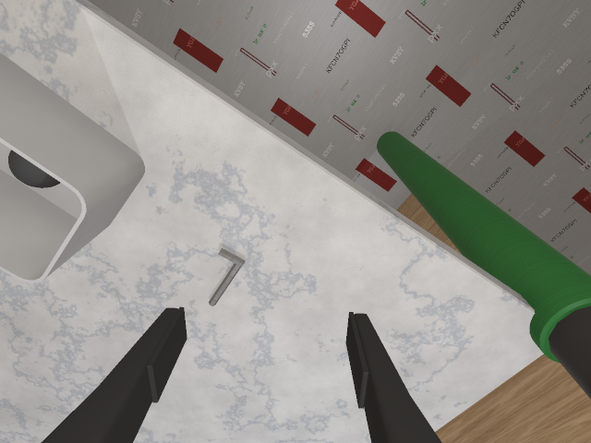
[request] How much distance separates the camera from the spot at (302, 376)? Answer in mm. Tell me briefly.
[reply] Looks like 397 millimetres.
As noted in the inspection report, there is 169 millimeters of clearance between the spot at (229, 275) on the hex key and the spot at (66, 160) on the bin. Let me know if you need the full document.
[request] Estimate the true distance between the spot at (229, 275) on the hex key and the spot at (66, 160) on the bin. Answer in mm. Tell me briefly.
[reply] 169 millimetres
